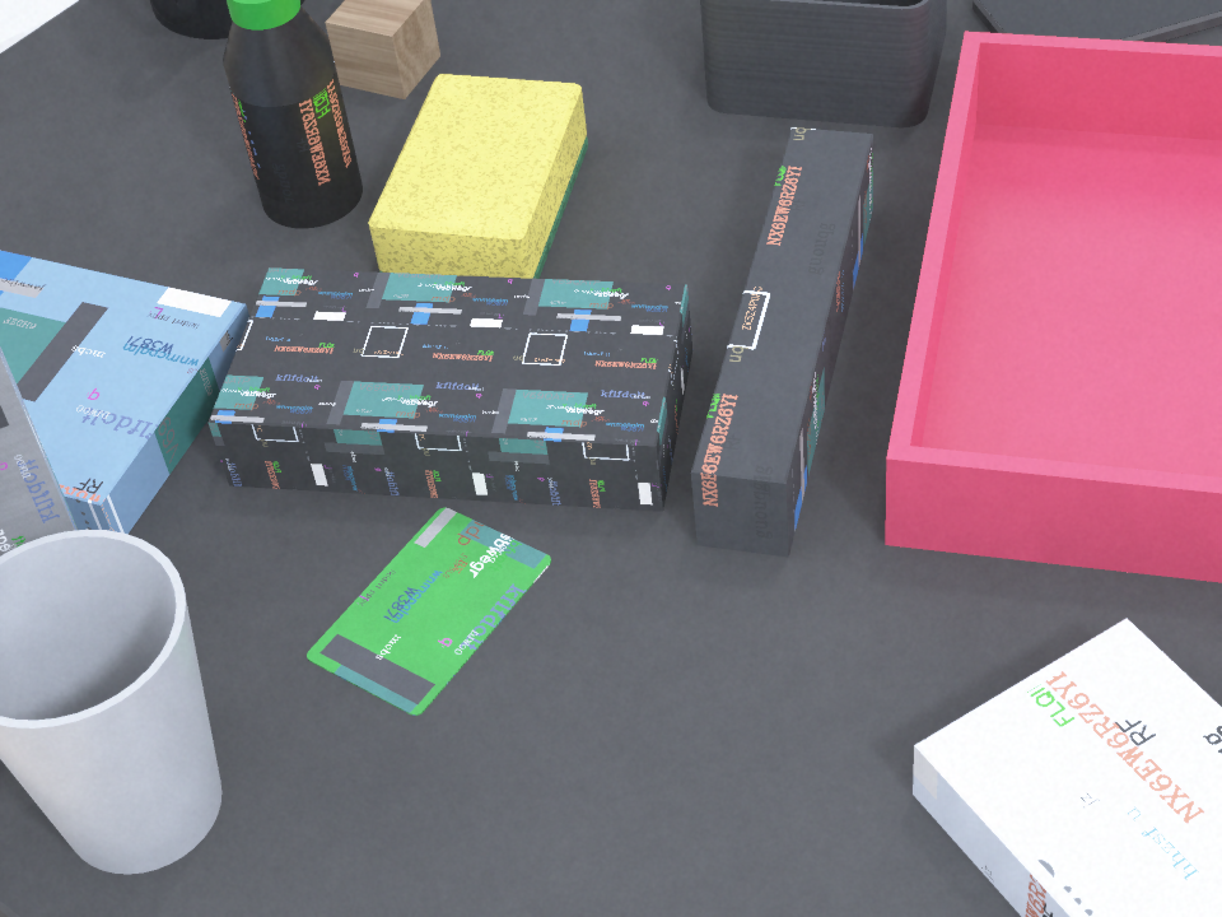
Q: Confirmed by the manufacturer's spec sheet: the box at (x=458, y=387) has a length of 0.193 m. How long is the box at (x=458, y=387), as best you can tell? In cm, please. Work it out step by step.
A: True size = 19.3 cm (your figure)
So the length is 19.3 cm.
